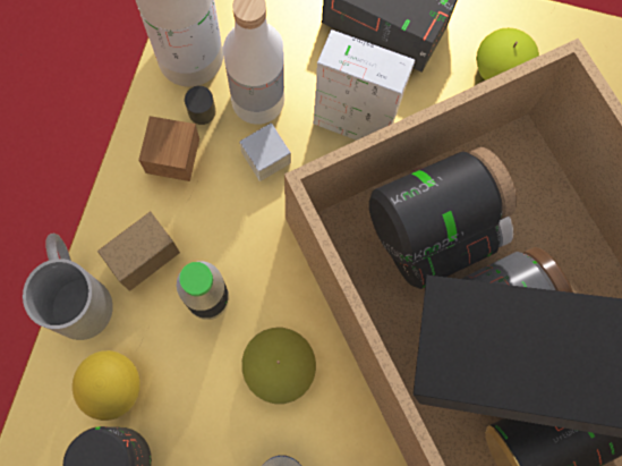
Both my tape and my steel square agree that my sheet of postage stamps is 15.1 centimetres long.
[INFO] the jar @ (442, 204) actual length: 12.7 centimetres
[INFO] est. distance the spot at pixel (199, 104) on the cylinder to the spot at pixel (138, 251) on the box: 17.4 centimetres
